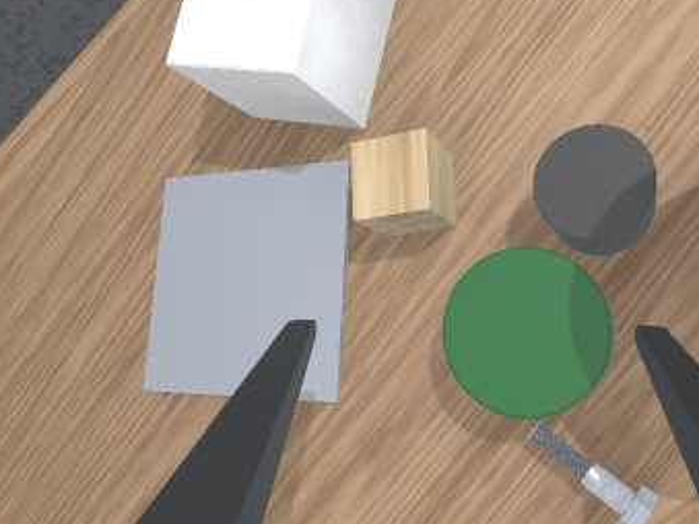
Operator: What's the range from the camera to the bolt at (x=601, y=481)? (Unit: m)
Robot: 0.16 meters
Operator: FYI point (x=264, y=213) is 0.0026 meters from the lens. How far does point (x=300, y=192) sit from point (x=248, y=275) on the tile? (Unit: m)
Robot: 0.04 meters
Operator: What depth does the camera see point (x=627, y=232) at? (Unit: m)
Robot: 0.152 meters
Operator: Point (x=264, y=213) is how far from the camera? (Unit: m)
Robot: That 0.0026 meters doesn't fit this picture. I'd estimate 0.243 meters.
